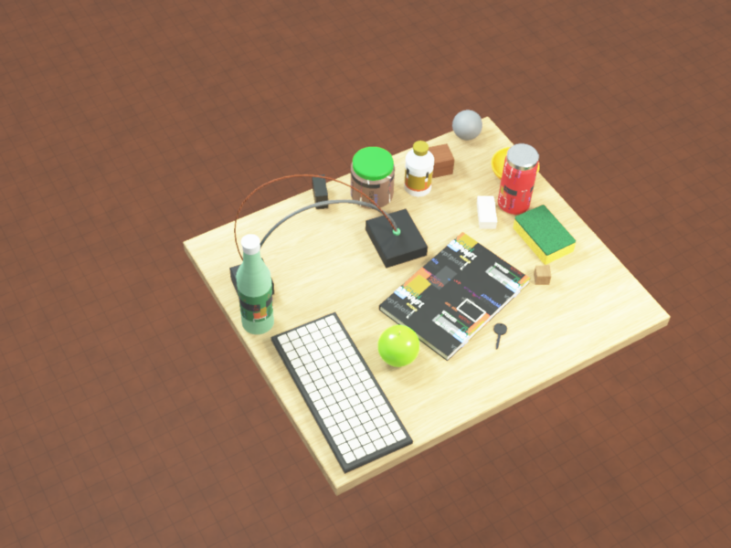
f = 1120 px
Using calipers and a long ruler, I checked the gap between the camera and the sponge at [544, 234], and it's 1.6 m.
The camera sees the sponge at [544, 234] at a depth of 1.6 m.
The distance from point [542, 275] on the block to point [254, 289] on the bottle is 0.41 m.
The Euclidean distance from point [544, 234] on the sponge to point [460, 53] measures 1.41 m.
